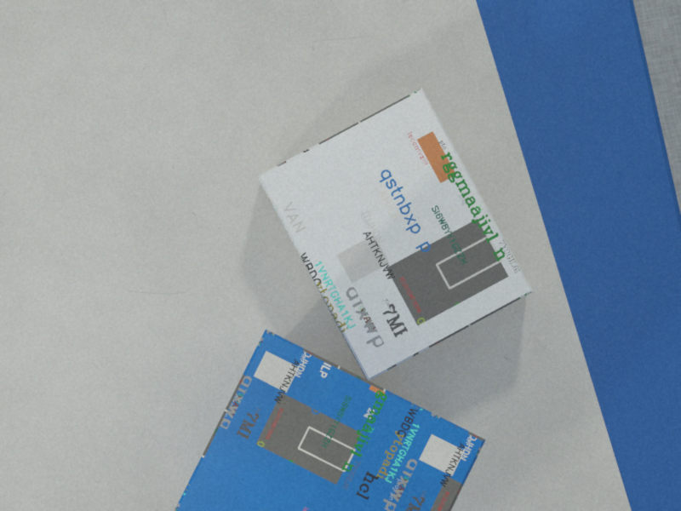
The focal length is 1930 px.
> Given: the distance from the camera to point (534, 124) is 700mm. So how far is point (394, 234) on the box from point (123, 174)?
103mm
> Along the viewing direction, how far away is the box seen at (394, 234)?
It's 673mm away.
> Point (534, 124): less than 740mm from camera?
yes
